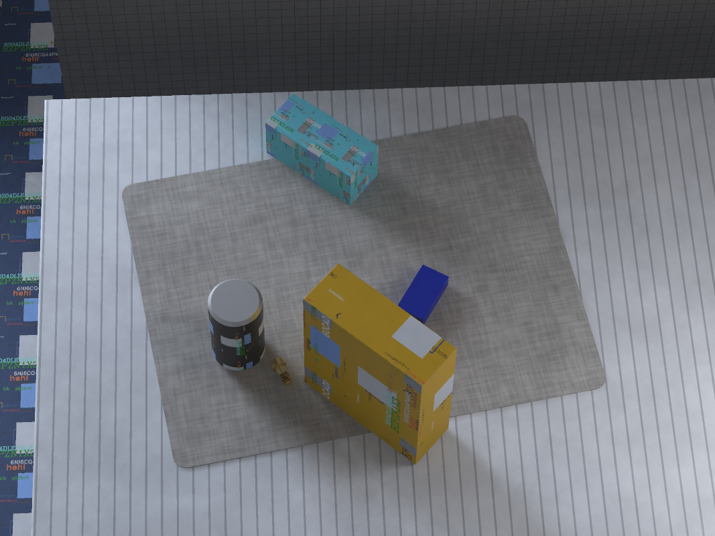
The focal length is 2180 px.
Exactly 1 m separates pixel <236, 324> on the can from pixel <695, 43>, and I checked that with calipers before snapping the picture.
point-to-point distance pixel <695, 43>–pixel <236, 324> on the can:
1 m
